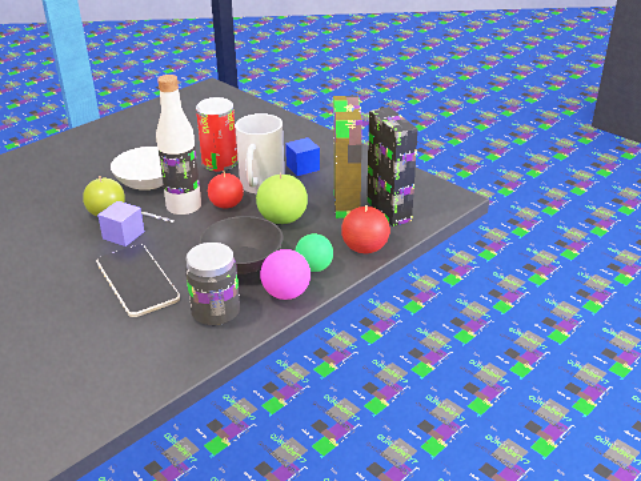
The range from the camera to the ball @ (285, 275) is 106cm.
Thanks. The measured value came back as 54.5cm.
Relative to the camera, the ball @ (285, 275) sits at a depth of 54.5cm.
